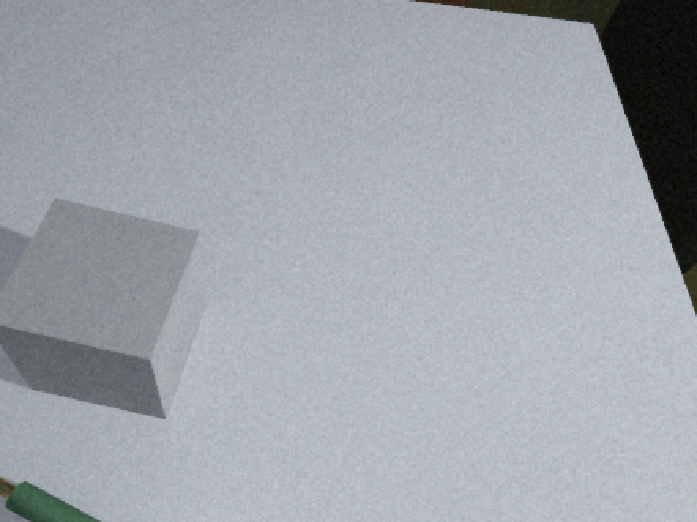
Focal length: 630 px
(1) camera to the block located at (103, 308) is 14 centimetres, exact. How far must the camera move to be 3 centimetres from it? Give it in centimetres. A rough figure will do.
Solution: That would be 11 centimetres.
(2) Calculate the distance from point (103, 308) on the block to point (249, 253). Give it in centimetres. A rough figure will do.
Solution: It comes to 6 centimetres.
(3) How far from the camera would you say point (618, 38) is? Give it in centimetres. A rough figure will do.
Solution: The camera is 135 centimetres from point (618, 38).
